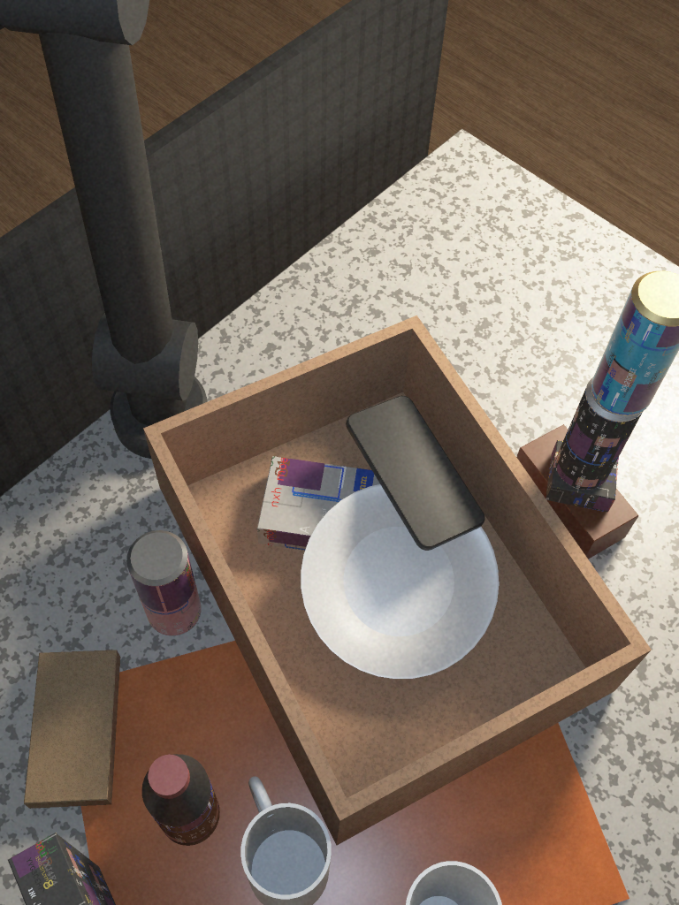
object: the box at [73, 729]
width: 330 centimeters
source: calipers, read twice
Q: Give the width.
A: I think there's been a mix-up: it looks like 7.5 centimeters, not 330 centimeters.
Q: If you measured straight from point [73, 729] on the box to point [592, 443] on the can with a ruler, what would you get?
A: About 53.4 centimeters
